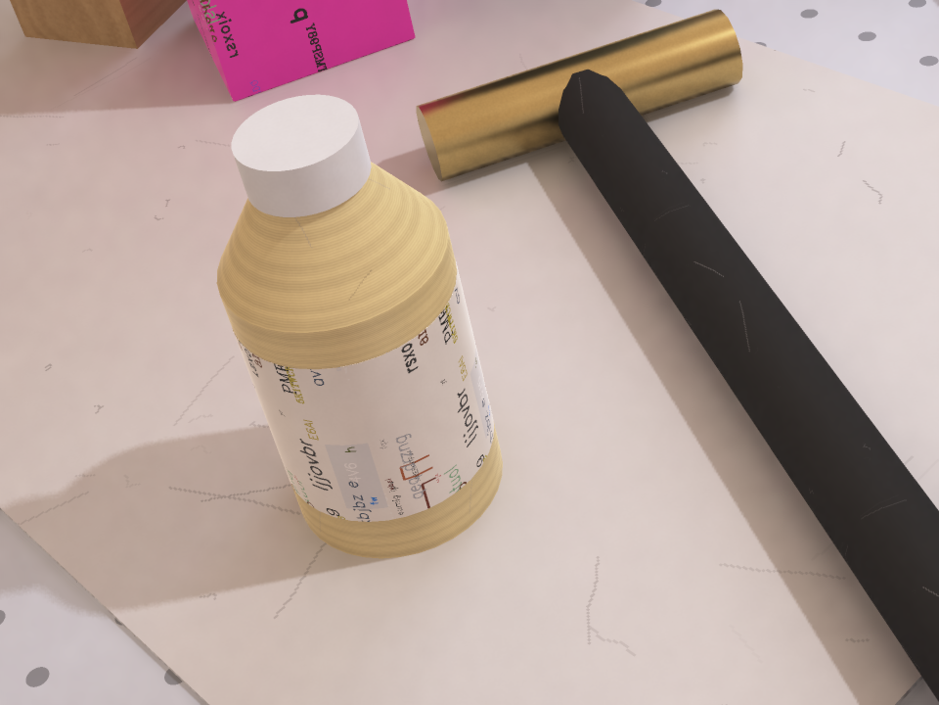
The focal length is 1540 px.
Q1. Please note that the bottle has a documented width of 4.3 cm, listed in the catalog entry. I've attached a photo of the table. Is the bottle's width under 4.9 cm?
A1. Yes.

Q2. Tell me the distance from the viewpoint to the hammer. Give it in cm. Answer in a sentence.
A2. The camera is 32.9 cm from the hammer.

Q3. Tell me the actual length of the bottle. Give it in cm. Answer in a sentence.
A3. It's 9.6 cm long.

